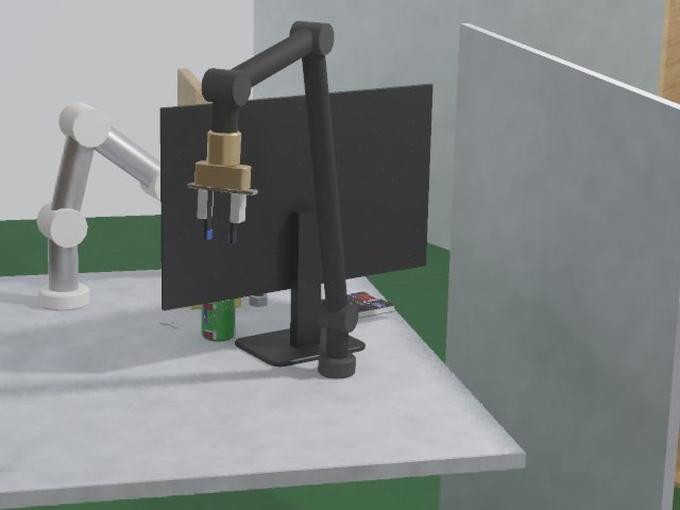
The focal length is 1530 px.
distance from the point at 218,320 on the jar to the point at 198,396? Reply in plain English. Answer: Measured point to point, the point at 218,320 on the jar and the point at 198,396 are 0.31 m apart.
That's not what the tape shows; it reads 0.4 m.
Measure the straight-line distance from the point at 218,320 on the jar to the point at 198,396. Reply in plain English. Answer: A string stretched from the point at 218,320 on the jar to the point at 198,396 would measure 0.4 m.
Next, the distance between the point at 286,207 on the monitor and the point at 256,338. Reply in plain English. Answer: Measured in 3D, the distance from the point at 286,207 on the monitor to the point at 256,338 is 0.37 m.
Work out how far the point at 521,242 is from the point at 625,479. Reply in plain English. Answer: The vector from the point at 521,242 to the point at 625,479 has a length of 0.84 m.
